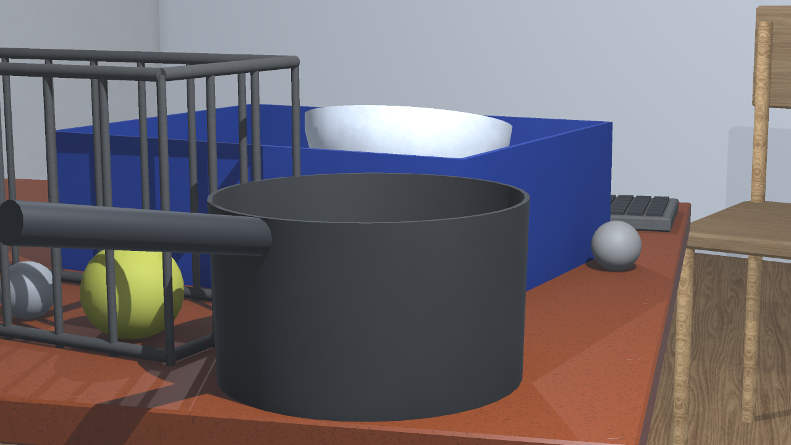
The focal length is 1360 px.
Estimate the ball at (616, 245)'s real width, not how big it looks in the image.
42 millimeters
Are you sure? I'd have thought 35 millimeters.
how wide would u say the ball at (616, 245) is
42 millimeters
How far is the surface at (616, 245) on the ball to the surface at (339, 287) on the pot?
448 millimeters
